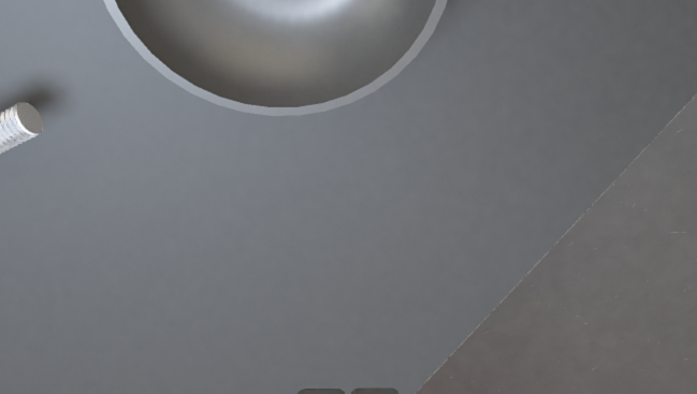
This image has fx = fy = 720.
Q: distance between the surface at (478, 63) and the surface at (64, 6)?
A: 5.2 inches
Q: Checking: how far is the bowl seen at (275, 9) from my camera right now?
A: 8.7 inches
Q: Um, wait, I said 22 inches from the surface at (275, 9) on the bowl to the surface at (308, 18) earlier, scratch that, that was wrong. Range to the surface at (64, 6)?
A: 8.8 inches
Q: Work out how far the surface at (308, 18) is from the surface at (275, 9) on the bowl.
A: 0.4 inches
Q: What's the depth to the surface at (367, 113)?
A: 9.9 inches
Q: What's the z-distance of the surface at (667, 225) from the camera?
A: 53.5 inches
